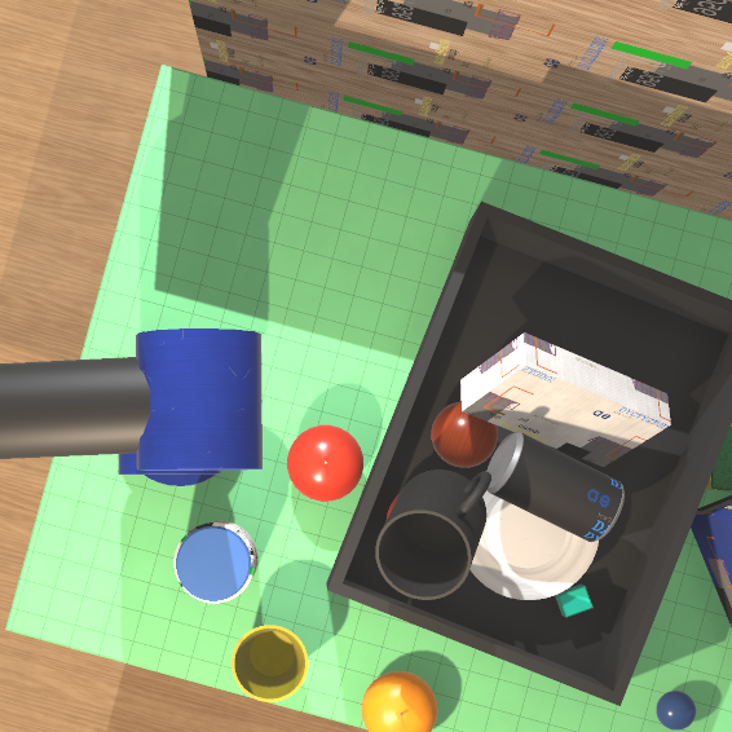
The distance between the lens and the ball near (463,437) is 1.67 m.
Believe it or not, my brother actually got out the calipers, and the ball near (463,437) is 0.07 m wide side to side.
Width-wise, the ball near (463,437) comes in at 0.07 m.
